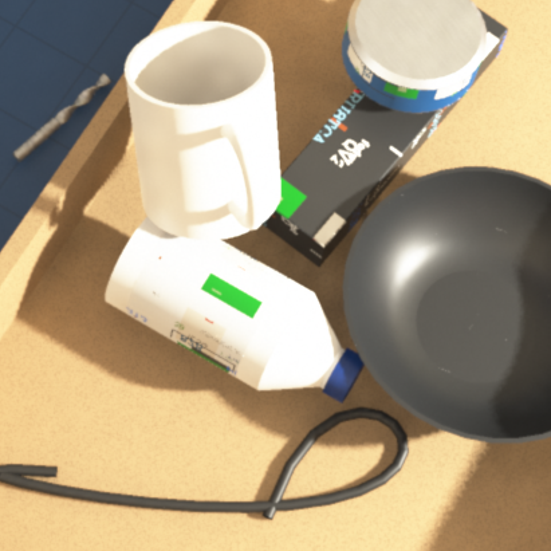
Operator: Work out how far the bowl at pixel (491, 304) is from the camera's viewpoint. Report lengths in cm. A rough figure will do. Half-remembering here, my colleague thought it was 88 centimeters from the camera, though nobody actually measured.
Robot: 111
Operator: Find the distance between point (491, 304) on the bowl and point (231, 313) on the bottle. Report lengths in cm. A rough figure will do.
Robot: 17
